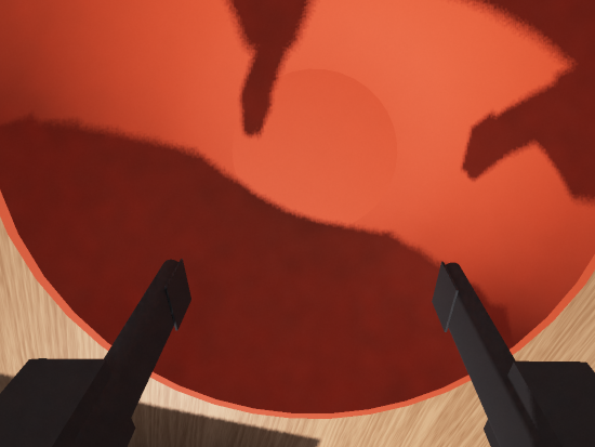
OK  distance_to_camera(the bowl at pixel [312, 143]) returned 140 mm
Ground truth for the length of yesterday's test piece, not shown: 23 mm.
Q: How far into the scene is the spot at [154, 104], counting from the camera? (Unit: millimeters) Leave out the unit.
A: 125
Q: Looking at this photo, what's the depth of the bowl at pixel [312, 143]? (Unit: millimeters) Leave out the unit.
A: 140
